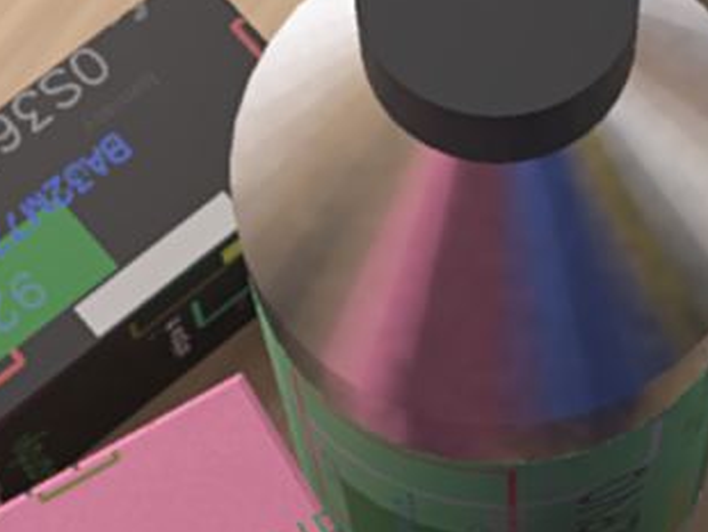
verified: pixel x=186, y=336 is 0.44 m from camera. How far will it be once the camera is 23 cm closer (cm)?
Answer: 21 cm
